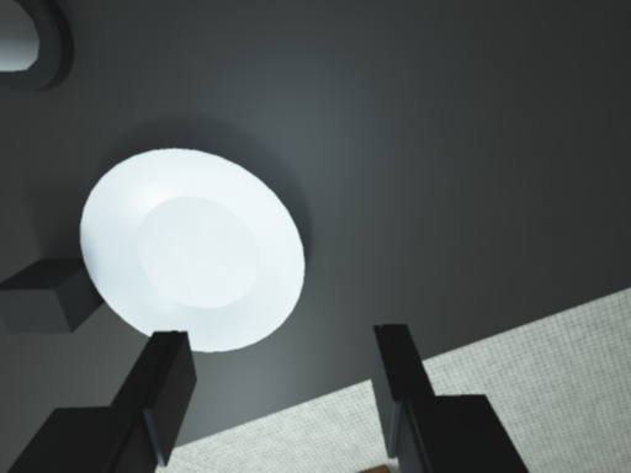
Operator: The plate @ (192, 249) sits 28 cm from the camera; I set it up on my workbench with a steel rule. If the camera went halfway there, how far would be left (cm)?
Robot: 14 cm.
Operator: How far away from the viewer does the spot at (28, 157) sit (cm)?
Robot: 26.1 cm.
